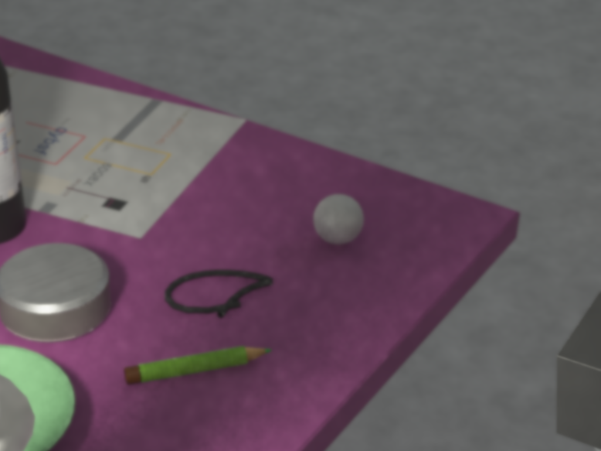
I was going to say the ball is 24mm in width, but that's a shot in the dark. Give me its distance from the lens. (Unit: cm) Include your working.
Real span ~ 3.8 cm
Endpoints: (314, 219), (362, 219)
Span in the image = 362 - 314 = 48 px
Focal length ~ 1280 px
Distance from the camera = focal length * real span / span in the image = 1280 * 3.8 / 48 = 101.3 cm
